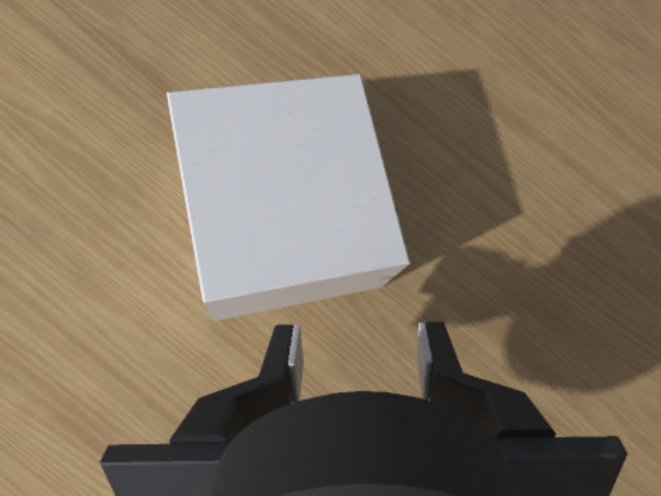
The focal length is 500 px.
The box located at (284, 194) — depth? 18.2 cm.
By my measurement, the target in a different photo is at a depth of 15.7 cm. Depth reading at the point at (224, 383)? 20.5 cm.
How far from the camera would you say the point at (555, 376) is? 22.5 cm.
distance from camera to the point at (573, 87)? 27.3 cm.
